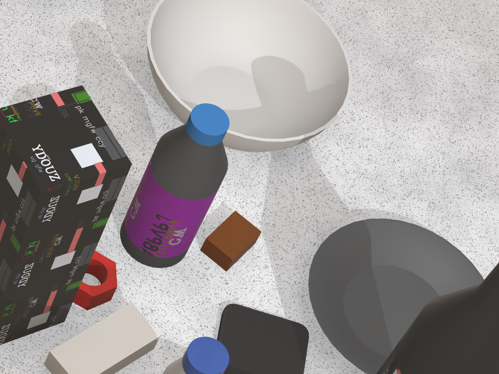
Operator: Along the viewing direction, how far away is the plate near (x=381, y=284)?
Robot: 1.485 m
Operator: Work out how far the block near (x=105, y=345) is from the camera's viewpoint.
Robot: 1.345 m
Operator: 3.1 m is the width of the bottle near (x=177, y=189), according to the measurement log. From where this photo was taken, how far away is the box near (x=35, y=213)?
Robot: 1.195 m
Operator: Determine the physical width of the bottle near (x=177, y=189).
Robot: That 3.1 m doesn't fit this picture. I'd estimate 0.056 m.
